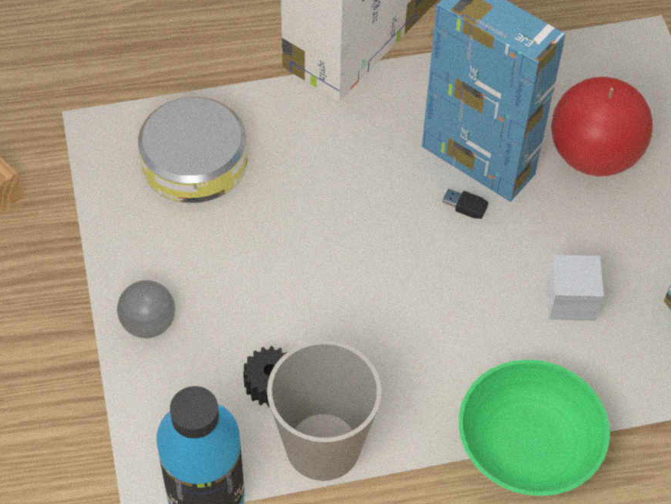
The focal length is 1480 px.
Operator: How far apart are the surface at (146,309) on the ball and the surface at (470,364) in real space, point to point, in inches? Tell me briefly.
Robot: Looks like 9.4 in.
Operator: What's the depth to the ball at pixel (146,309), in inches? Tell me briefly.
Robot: Maybe 41.9 in.
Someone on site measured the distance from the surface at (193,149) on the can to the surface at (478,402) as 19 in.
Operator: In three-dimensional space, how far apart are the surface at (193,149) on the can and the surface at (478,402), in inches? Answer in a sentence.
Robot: The answer is 19 in.
